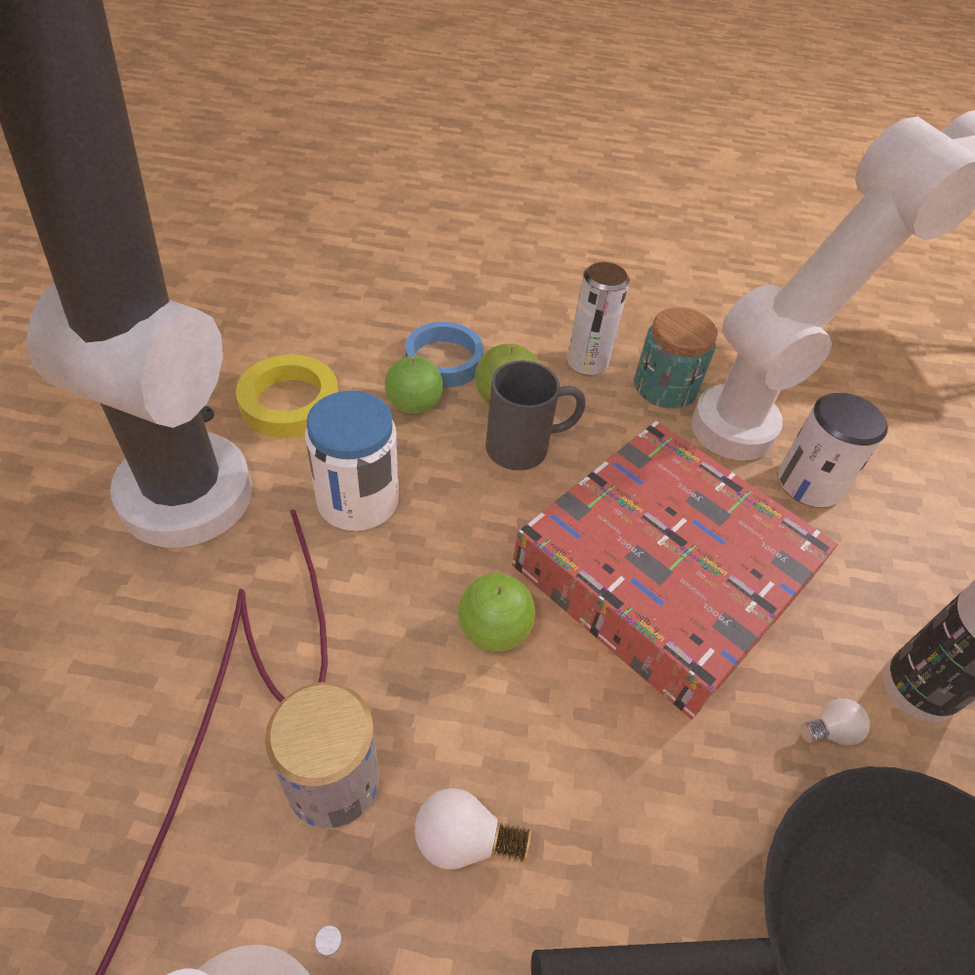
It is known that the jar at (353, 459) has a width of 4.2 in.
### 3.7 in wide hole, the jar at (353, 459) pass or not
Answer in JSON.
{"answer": false}

